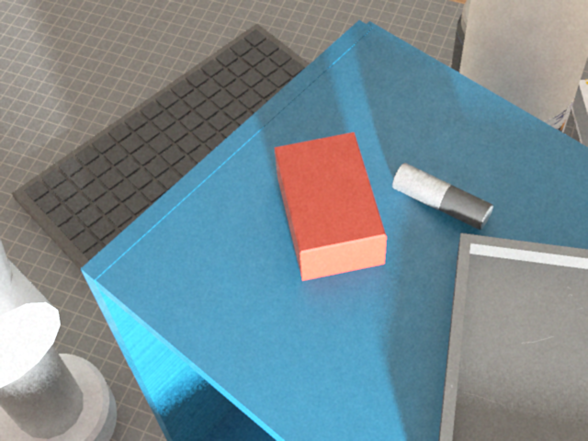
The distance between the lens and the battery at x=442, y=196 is 0.452 m.
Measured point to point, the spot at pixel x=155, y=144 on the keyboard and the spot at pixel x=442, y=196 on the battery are 0.448 m apart.
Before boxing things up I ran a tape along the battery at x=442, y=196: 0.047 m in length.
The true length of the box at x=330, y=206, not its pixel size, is 0.062 m.
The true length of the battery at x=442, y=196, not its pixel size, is 0.047 m.
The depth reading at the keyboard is 0.781 m.
